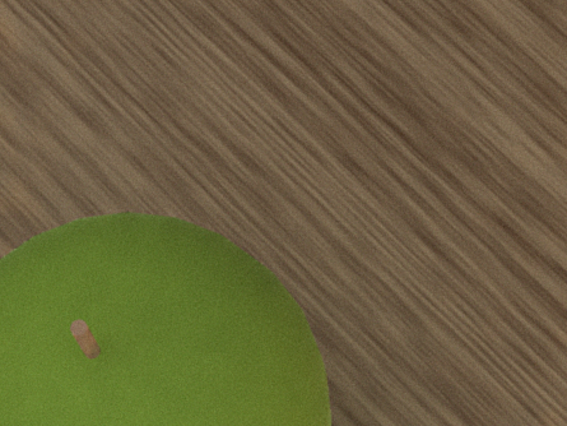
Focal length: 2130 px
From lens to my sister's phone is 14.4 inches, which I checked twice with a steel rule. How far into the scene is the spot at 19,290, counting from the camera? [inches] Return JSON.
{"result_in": 13.1}
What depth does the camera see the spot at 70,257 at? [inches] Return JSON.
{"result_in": 13.2}
